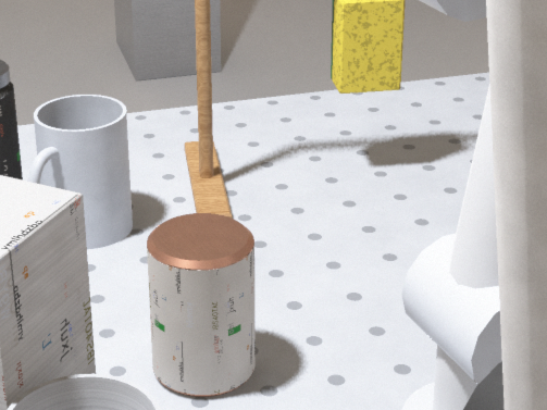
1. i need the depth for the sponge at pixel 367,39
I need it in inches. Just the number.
41.2
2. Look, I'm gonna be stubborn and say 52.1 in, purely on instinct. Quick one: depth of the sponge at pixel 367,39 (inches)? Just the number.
41.2
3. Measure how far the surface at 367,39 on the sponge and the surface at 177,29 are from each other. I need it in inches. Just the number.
83.6
